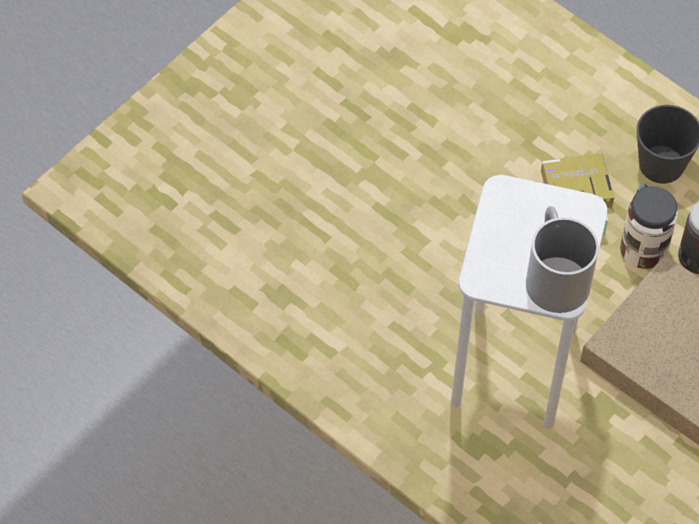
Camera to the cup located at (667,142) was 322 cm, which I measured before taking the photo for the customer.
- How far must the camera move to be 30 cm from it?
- 292 cm
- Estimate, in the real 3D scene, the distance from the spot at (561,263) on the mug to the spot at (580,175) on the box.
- 41 cm
